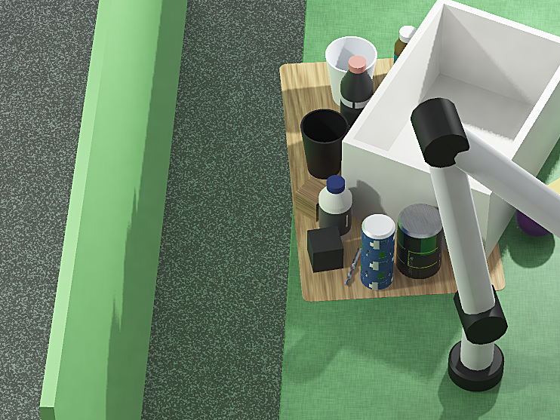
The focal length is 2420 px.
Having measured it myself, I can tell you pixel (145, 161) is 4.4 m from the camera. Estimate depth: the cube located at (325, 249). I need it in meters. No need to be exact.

3.7

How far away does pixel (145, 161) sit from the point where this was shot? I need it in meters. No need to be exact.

4.4

